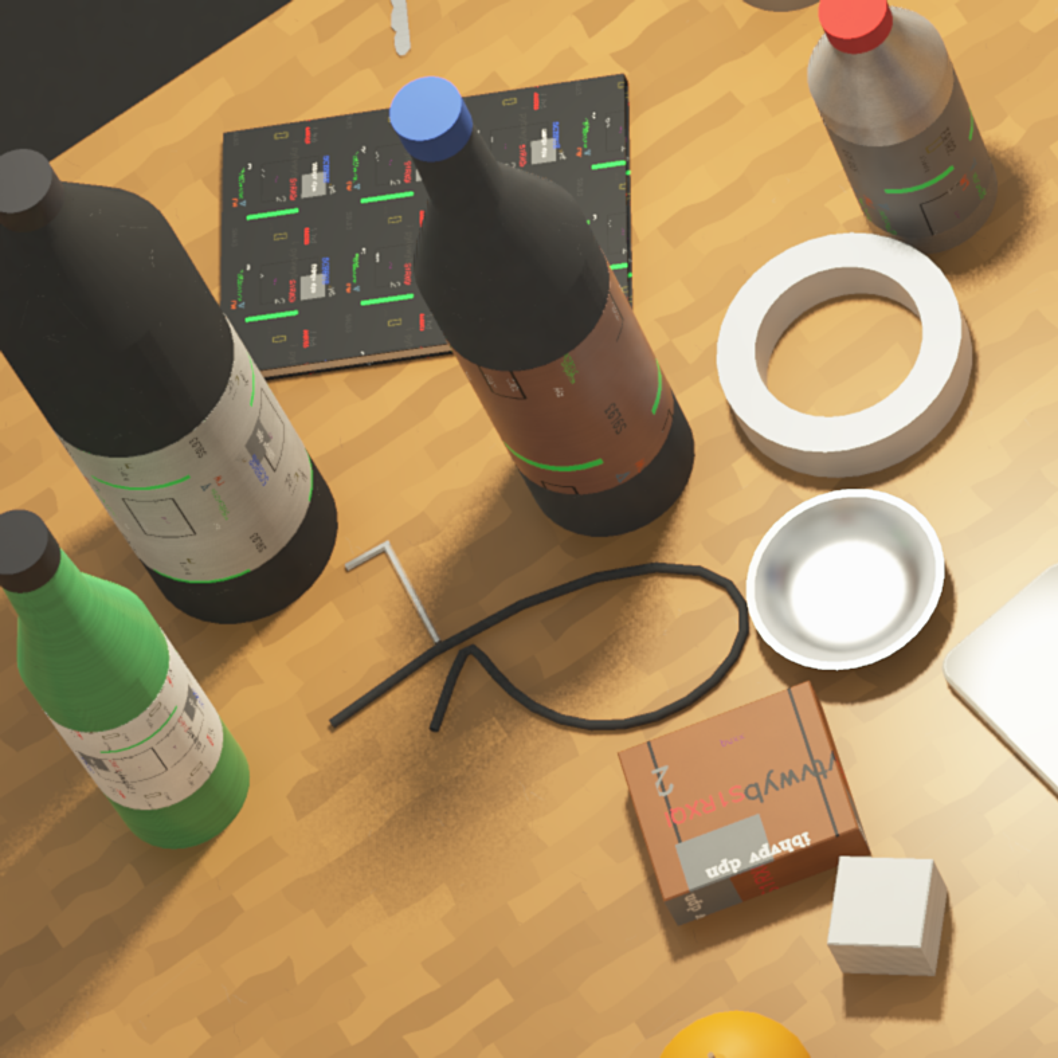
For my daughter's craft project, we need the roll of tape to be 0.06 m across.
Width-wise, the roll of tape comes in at 0.11 m.
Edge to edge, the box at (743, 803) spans 0.09 m.
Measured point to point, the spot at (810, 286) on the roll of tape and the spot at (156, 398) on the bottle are 0.32 m apart.
